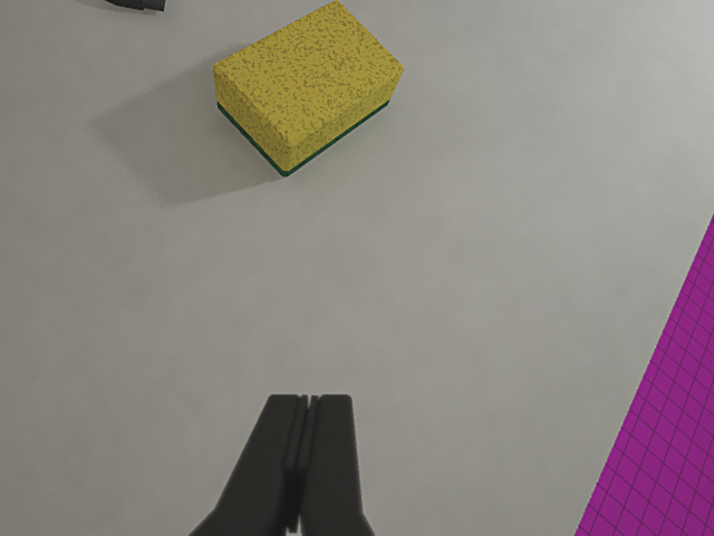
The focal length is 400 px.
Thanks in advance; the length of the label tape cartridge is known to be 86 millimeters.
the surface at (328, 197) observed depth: 244 millimeters
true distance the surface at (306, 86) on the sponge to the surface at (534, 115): 184 millimeters
